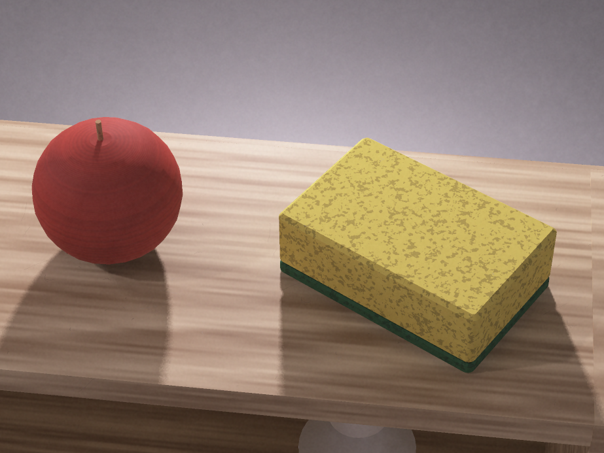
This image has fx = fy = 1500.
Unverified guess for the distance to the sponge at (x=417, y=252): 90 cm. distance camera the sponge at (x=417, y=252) 64.5 cm.
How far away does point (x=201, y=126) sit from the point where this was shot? 141.4 cm.
